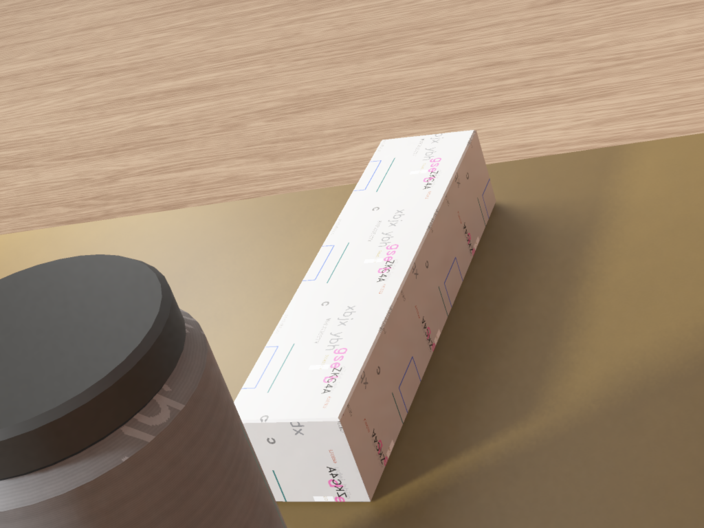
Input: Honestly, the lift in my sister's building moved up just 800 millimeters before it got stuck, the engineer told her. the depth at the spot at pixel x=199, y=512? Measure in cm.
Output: 37.2 cm
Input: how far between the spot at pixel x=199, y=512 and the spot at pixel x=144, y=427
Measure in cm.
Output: 3.1 cm
